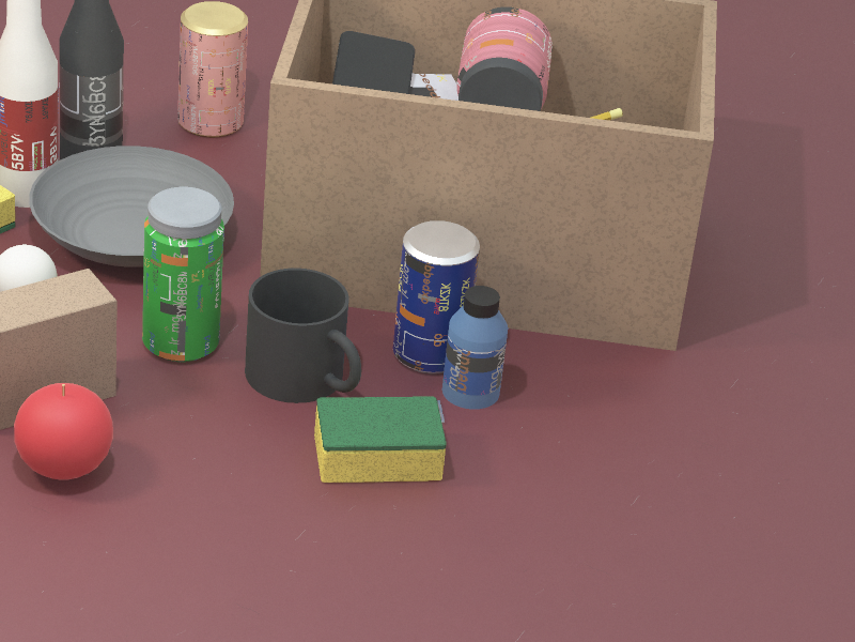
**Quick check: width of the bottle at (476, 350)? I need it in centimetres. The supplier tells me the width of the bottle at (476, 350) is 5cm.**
5cm

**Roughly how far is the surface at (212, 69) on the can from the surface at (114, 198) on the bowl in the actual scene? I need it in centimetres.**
17cm

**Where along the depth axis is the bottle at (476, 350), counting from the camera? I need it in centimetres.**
199cm

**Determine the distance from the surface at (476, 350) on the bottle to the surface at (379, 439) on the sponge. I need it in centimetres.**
13cm

